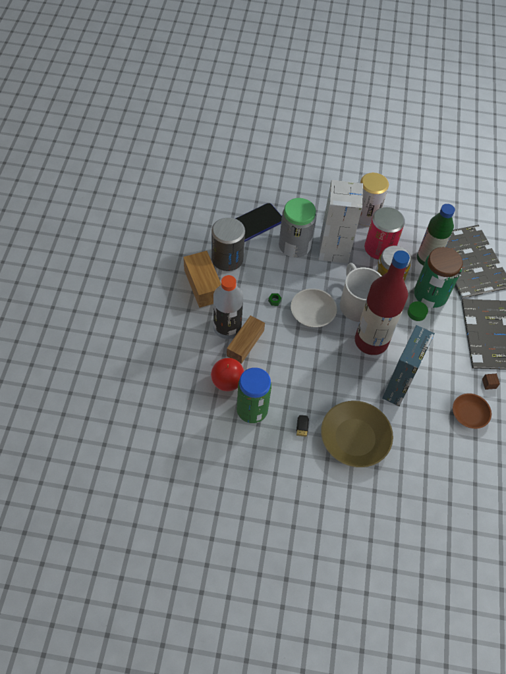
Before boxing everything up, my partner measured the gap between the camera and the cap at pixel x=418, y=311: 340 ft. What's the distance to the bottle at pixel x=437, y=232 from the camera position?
Roughly 5.3 ft.
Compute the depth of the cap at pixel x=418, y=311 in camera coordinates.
That 340 ft doesn't fit this picture. I'd estimate 5.4 ft.
